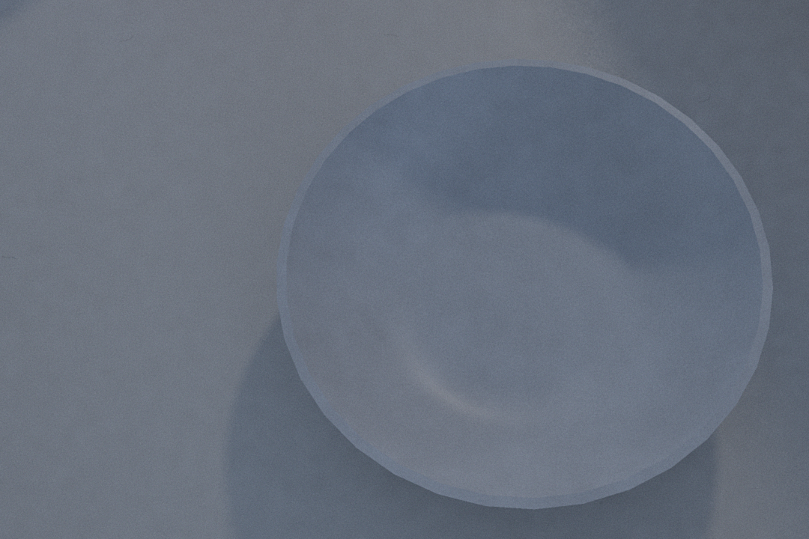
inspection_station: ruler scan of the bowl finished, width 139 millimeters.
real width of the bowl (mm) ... 139
